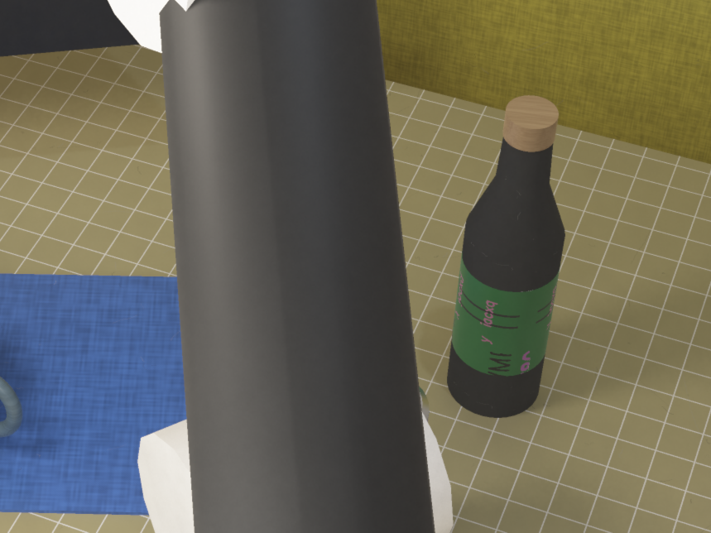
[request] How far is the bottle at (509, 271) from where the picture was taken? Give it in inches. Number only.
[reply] 44.8
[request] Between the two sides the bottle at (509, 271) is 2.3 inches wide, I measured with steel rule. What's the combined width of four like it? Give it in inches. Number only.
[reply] 9.2
